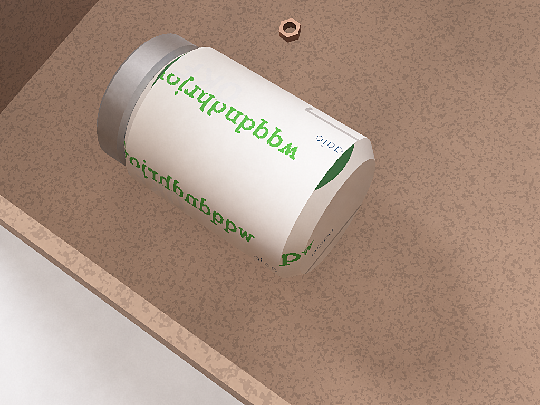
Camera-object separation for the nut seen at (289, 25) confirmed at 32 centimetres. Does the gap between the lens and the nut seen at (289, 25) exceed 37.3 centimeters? Nope.
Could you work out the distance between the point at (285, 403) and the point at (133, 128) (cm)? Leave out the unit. 14.5
